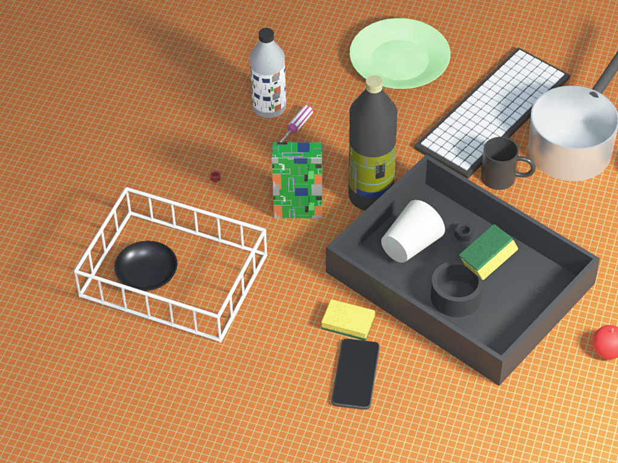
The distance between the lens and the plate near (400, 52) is 11.5ft.
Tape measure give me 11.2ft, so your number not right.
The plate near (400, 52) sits 11.2ft from the camera.
